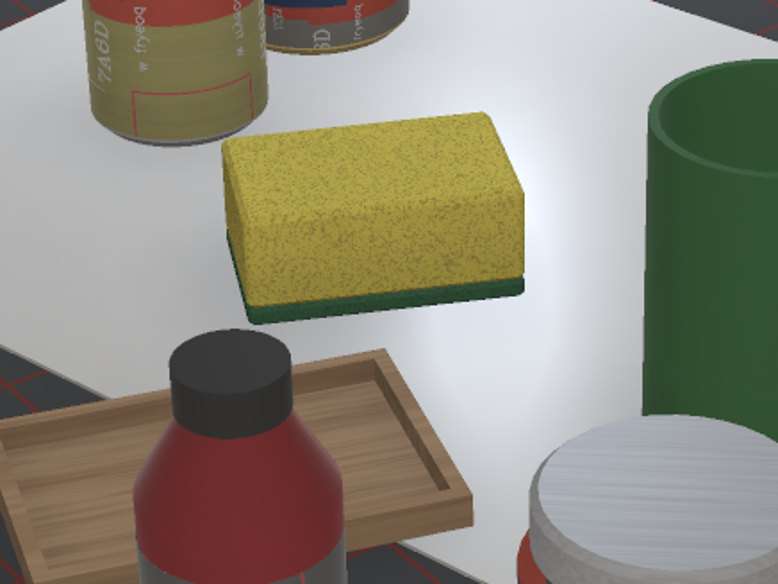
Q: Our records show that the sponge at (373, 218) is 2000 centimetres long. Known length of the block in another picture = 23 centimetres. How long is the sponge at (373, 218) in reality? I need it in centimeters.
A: 2000 centimetres can't be right. It looks like about 10 centimetres.
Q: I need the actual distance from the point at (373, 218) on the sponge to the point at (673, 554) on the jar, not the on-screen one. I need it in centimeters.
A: 34 centimetres
